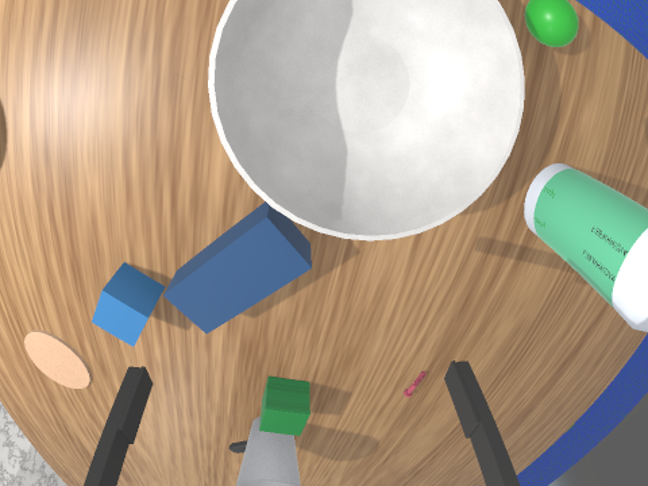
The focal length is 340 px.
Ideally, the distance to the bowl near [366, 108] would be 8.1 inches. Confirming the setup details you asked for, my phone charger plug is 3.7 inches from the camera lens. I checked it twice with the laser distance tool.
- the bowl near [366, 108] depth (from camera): 8 inches
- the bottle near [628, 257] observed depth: 5.5 inches
